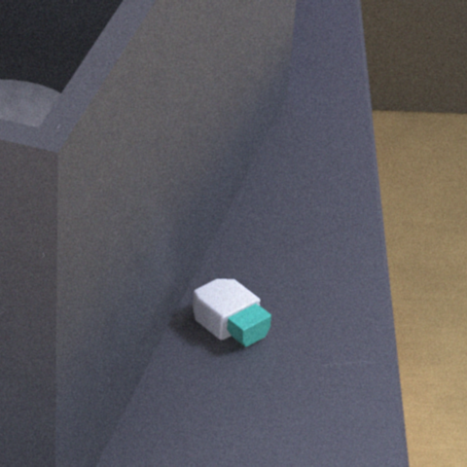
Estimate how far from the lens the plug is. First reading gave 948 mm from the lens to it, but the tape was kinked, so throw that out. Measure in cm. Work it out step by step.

Physical span ≈ 3.2 cm
Edge pixels: (199, 287), (263, 337)
Span in pixels = √((263 − 199)² + (337 − 287)²) = 81 px
Focal length ≈ 2140 px
Distance = focal length × physical span / span in pixels = 2140 × 3.2 / 81 = 84.5 cm
